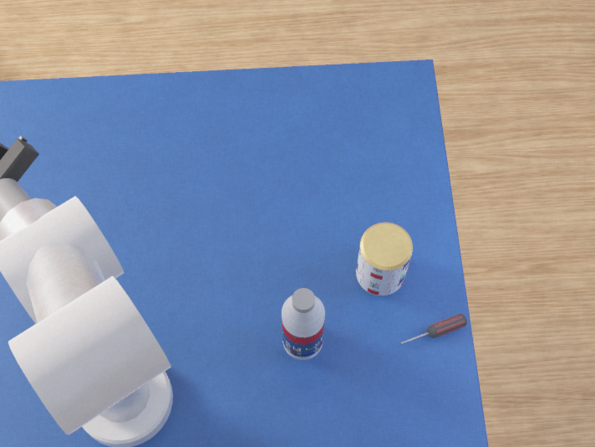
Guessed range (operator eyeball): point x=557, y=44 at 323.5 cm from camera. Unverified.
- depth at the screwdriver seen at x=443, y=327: 135.6 cm
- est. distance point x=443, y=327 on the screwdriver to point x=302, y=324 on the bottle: 24.1 cm
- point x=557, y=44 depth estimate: 266.4 cm
